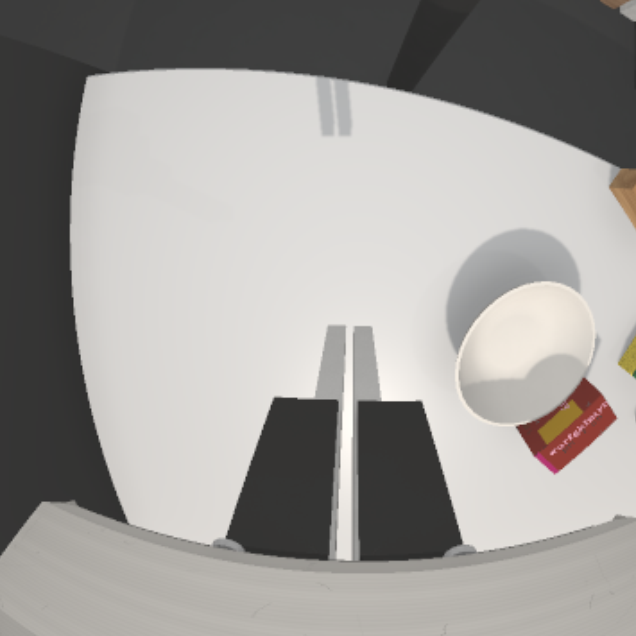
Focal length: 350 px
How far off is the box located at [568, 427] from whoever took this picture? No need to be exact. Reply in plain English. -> 9 in, roughly.
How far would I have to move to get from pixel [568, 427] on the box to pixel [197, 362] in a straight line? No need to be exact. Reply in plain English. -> That's roughly 13 in.
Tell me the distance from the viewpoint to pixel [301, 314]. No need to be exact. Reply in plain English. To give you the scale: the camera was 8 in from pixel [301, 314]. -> You said it's 8 in.
